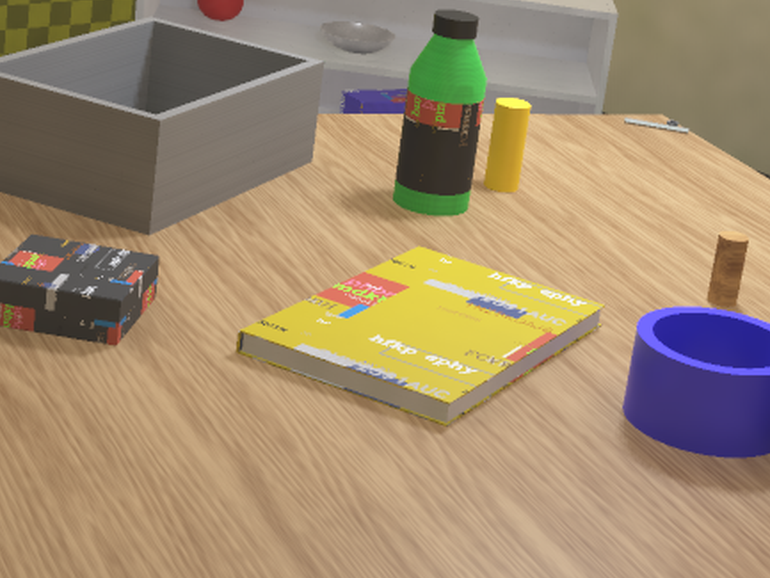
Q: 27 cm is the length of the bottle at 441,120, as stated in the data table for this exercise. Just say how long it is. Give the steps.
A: True size = 27.0 cm (from the question)
So the length is 27.0 cm.
